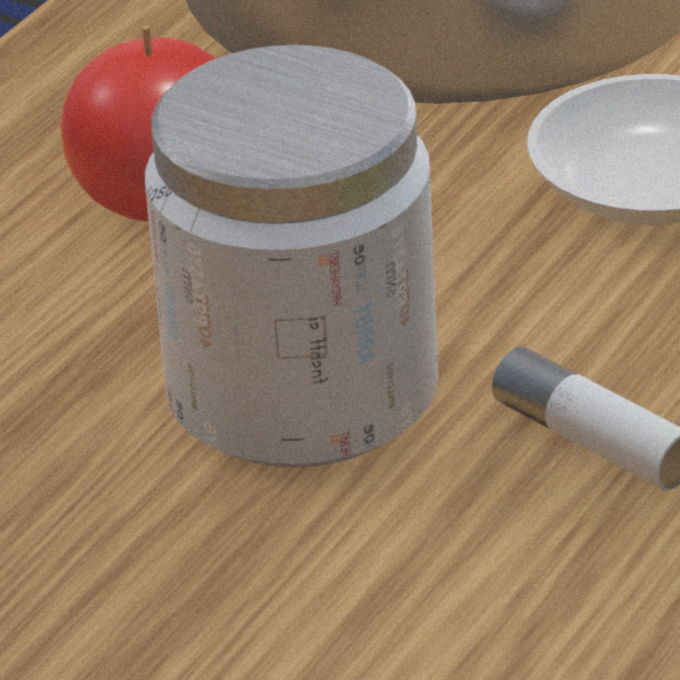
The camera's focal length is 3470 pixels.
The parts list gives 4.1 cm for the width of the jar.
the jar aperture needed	4.1 cm
